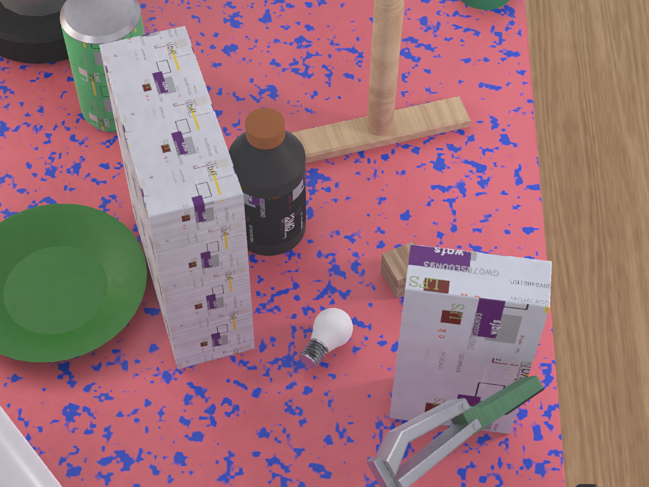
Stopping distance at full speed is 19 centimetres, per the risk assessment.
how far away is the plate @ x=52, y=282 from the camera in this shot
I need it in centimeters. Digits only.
100.2

